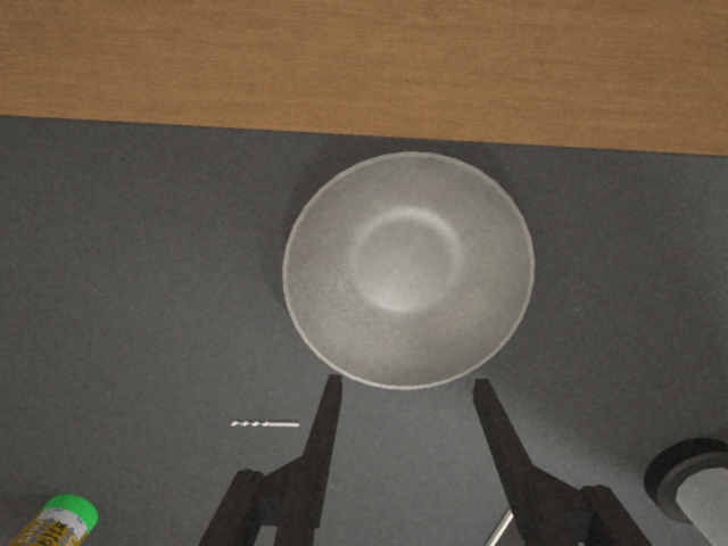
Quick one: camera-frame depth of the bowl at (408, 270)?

around 0.285 m

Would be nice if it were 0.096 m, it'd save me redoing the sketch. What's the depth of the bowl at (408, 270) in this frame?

around 0.285 m

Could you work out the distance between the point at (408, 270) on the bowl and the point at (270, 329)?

around 0.13 m

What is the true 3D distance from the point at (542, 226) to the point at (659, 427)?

around 0.237 m

